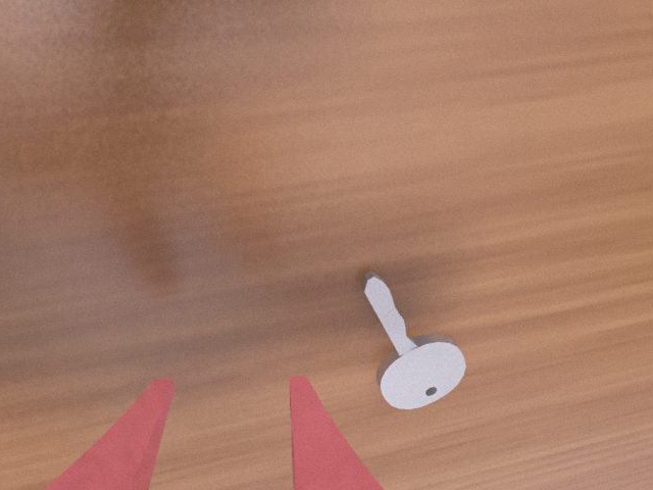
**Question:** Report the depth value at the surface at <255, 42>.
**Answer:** 8.8 centimetres

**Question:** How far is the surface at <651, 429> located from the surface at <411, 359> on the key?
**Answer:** 14.3 centimetres

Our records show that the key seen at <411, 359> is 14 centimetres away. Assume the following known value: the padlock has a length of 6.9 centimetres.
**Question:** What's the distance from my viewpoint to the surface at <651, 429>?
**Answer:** 21.2 centimetres

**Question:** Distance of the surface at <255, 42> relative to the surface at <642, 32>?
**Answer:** 8.6 centimetres

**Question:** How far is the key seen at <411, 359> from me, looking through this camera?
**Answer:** 14 centimetres

